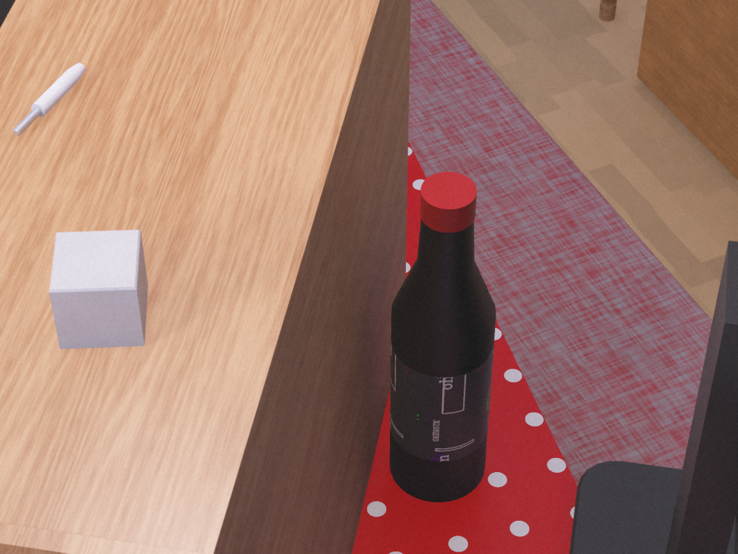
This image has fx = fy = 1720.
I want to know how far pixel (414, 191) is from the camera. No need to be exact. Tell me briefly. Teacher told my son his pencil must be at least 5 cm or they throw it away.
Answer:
Somewhere near 126 cm.
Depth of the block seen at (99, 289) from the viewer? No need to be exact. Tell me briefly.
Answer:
Depth: 66 cm.
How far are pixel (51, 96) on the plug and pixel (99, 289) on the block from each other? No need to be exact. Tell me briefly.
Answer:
Close to 16 cm.
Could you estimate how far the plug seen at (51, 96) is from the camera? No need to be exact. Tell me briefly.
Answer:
Roughly 79 cm.
